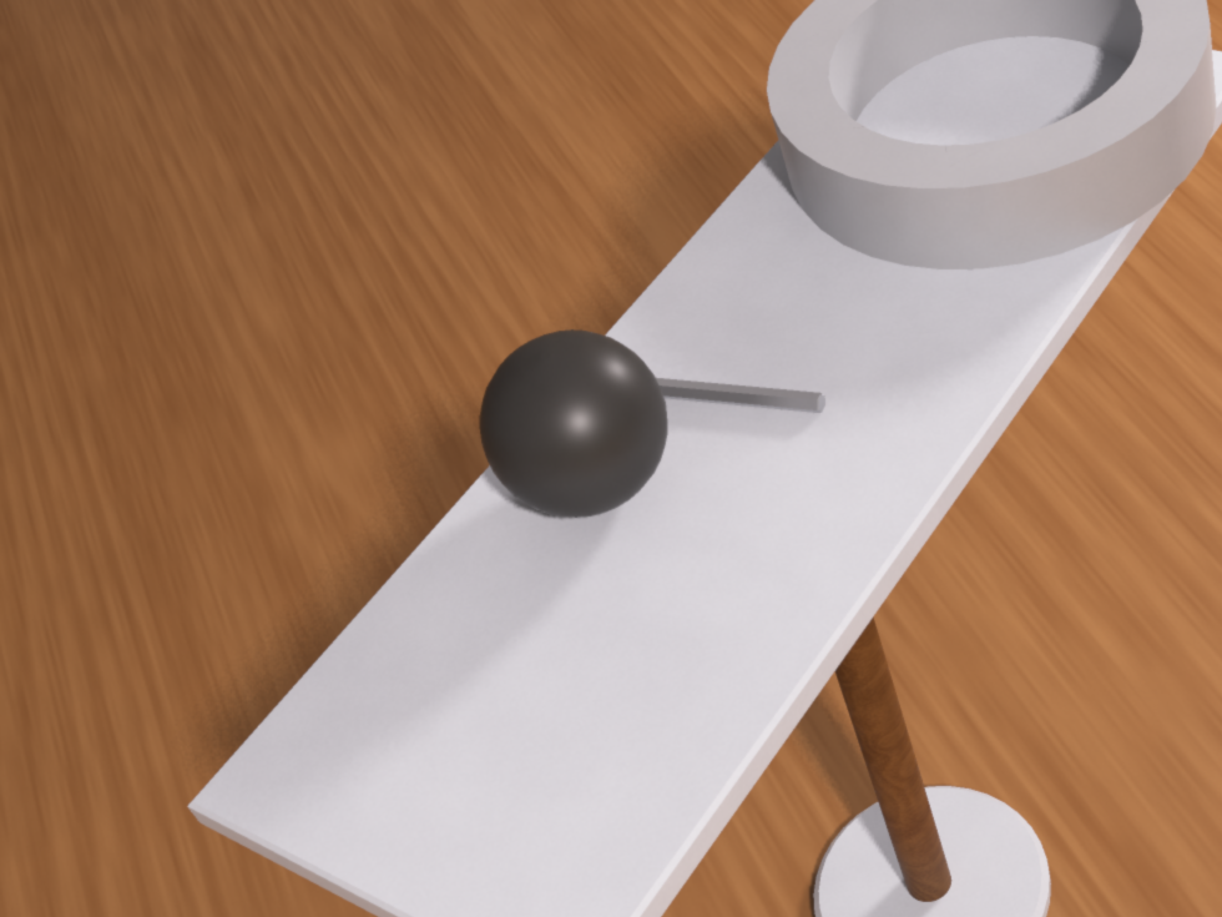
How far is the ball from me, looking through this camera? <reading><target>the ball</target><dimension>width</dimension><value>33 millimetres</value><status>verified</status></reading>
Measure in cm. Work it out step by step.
Physical size = 3.3 cm (as stated)
Edge pixels: (507, 489), (639, 357)
Size in the image = √((639 − 507)² + (489 − 357)²) = 187 px
Focal length ≈ 1960 px
Distance from the camera = focal length × physical size / size in the image = 1960 × 3.3 / 187 = 34.6 cm
